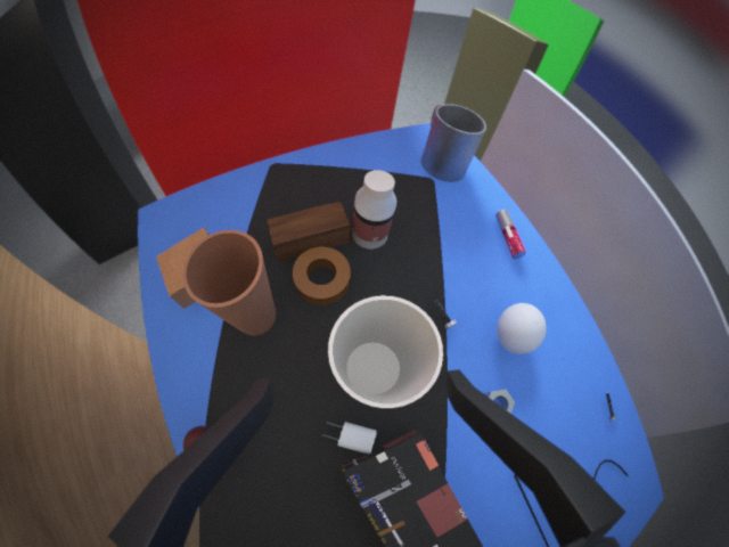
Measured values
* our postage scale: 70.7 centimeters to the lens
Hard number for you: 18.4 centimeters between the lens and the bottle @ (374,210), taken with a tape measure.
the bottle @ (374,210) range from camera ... 18.4 centimeters.
